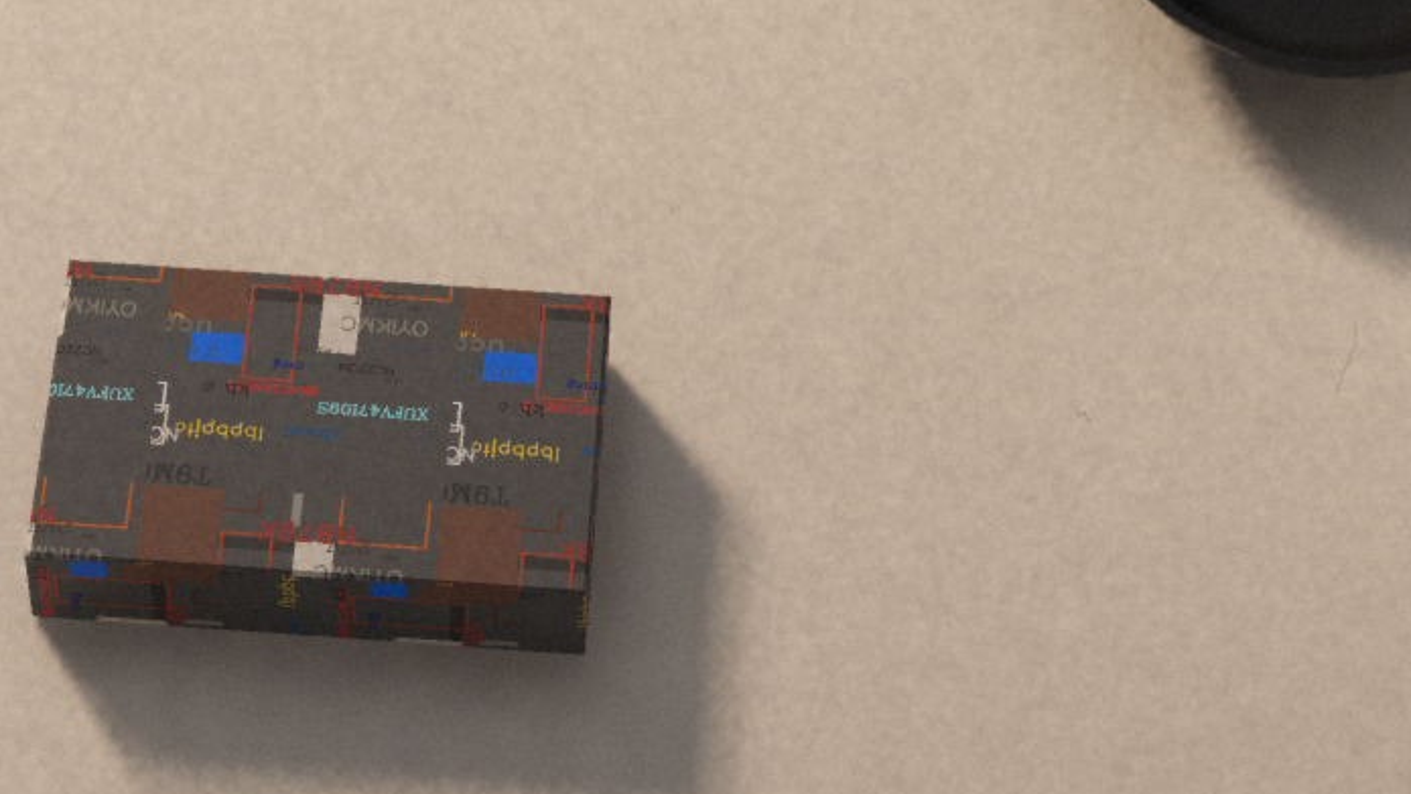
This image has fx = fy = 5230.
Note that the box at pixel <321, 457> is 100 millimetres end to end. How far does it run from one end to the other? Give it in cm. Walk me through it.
Real size ≈ 10.0 cm (from the question)
So the length is 10.0 cm.
